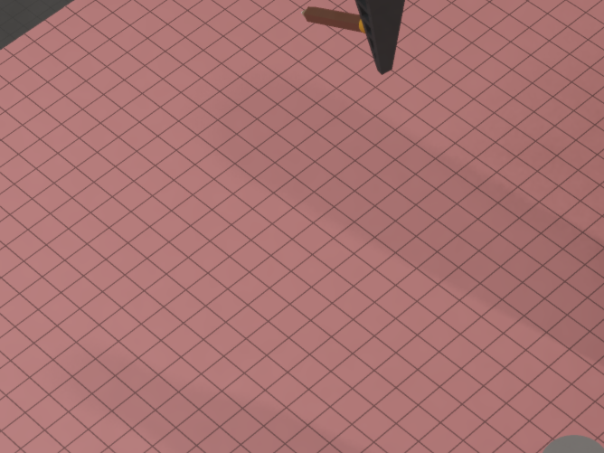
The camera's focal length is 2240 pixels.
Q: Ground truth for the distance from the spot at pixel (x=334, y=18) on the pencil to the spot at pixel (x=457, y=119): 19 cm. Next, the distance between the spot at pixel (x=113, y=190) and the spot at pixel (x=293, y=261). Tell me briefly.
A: It comes to 11.4 cm.
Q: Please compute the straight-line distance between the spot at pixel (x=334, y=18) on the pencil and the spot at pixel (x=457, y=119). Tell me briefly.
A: 19 cm
